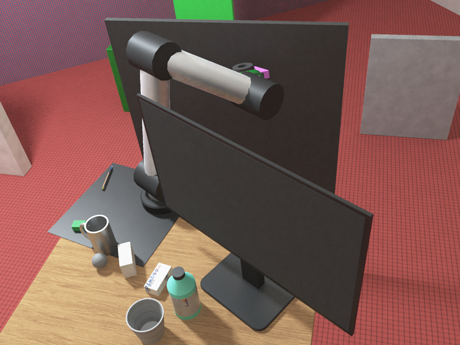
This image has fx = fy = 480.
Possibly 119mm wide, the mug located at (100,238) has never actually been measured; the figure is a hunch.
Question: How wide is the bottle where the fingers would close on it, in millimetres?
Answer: 65mm

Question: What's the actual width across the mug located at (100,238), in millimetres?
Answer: 65mm

